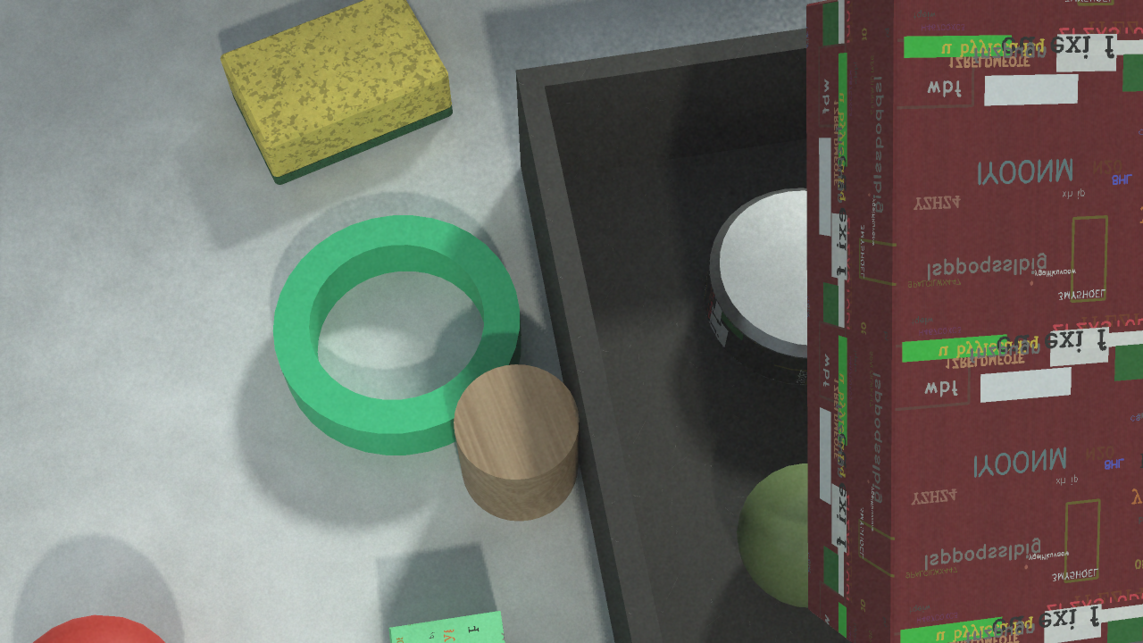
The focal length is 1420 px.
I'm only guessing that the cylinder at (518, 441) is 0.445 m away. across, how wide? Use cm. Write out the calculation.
Distance ≈ 56.5 cm
Edge pixels: (456, 442), (578, 442)
Span in pixels = 578 − 456 = 122 px
Actual span = distance × span in pixels ÷ focal length = 56.5 × 122 ÷ 1420 = 4.9 cm
